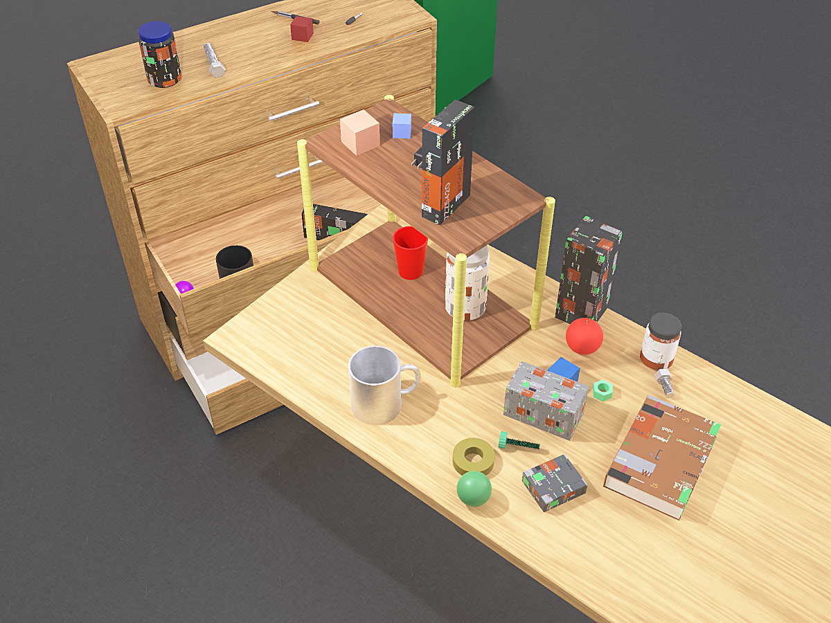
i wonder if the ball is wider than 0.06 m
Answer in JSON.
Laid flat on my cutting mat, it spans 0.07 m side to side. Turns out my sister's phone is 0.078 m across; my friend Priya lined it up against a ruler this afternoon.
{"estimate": true}

